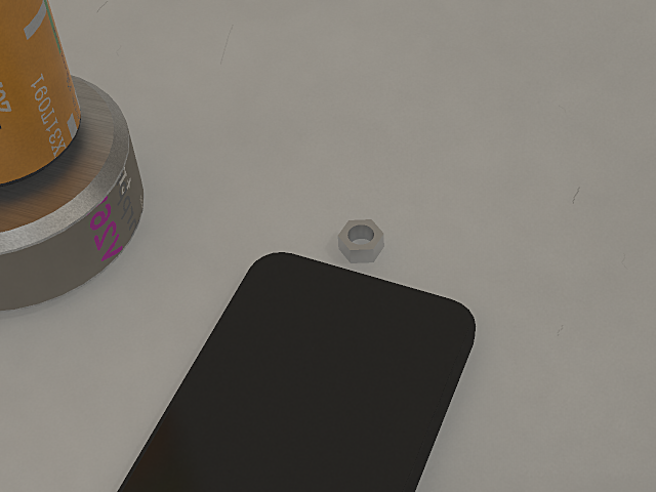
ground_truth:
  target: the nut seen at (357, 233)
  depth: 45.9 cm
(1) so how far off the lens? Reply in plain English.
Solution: From what you told me, 45.9 cm.
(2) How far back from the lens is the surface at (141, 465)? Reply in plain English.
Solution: The depth is 38.1 cm.
